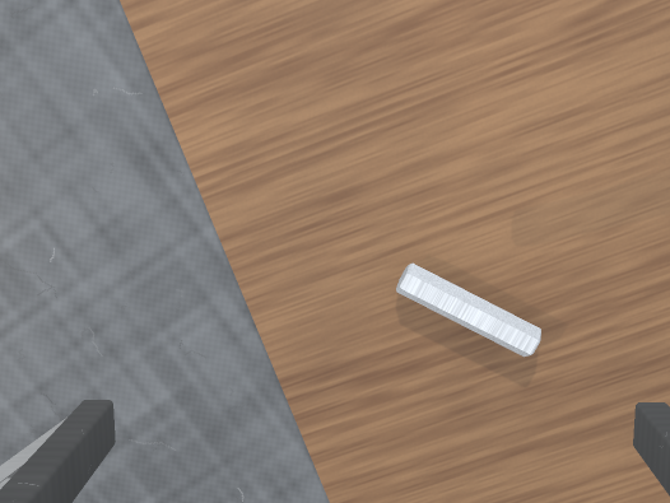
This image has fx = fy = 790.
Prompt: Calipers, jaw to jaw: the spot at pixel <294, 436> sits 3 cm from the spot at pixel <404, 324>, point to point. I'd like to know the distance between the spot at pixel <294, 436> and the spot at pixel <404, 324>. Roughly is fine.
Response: 3 cm

